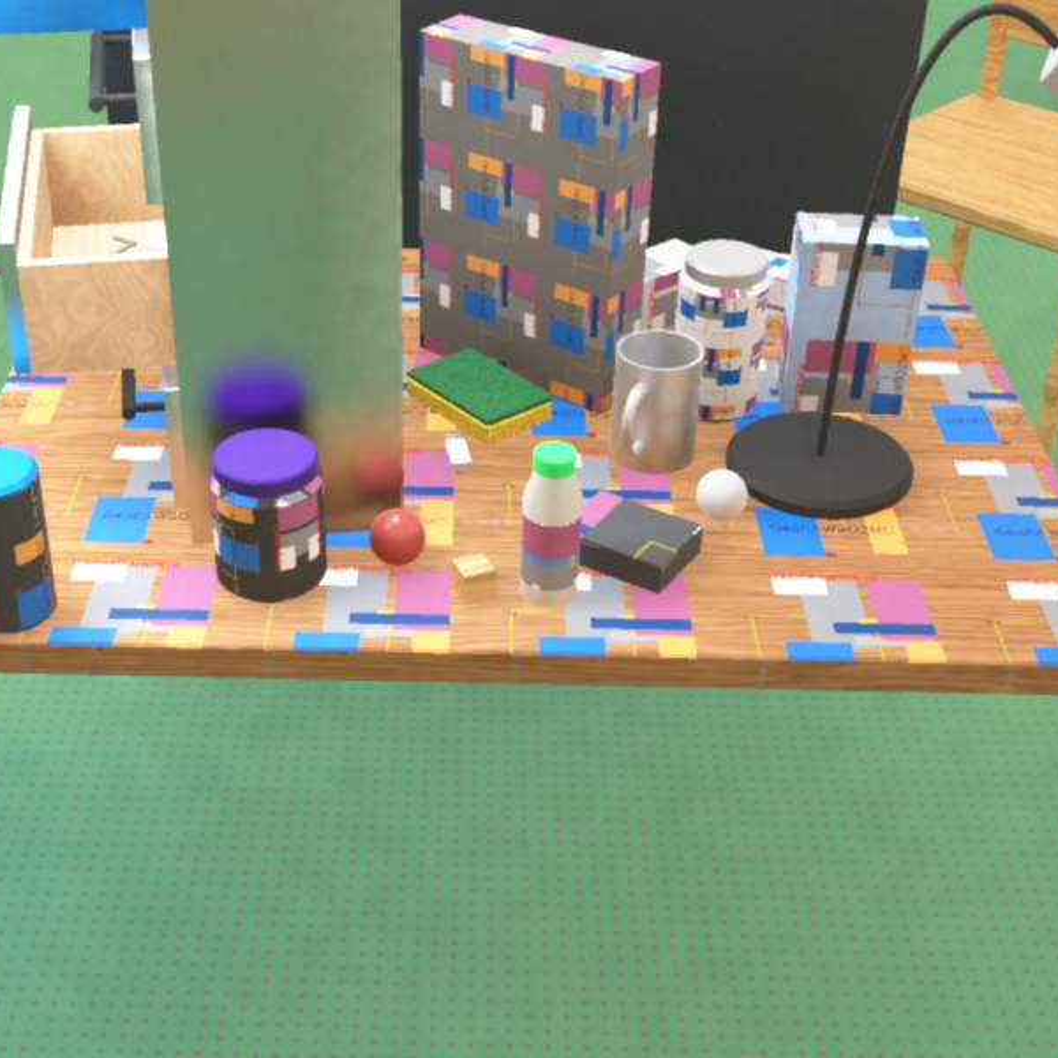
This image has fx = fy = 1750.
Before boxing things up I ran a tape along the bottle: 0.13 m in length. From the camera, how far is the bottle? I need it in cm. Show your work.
Actual size = 13.0 cm, as given
Edge pixels: (548, 607), (555, 441)
Size in pixels = √((555 − 548)² + (607 − 441)²) = 166 px
Distance = focal length × actual size ÷ size in pixels = 1750 × 13.0 ÷ 166 = 137.0 cm
